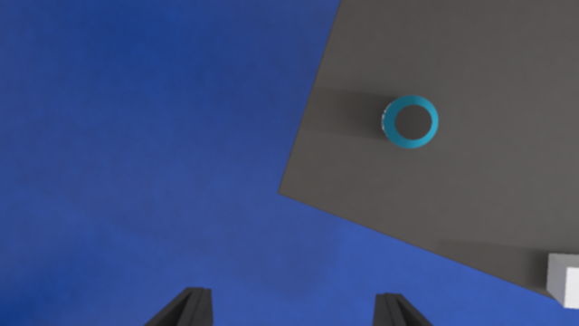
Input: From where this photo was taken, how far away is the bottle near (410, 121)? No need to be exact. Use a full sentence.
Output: The distance between the lens and the bottle near (410, 121) is 0.32 m.
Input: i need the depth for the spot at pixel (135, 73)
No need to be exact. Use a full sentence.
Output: Seen from the camera, the spot at pixel (135, 73) lies at a depth of 1.21 m.
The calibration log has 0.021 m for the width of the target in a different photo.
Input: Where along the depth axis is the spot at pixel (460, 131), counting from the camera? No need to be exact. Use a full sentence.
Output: Along the camera's viewing axis, the spot at pixel (460, 131) is 0.42 m out.
